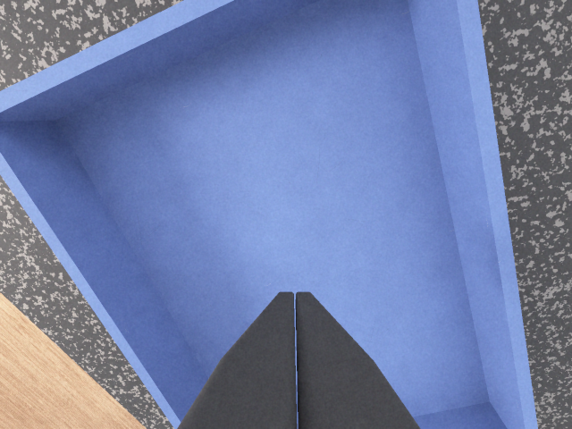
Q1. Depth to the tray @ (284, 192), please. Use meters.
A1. 0.178 m.

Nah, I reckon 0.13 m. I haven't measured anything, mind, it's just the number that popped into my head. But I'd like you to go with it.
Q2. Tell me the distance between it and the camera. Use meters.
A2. 0.178 m.

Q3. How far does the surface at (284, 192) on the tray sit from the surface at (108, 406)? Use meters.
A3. 1.745 m.

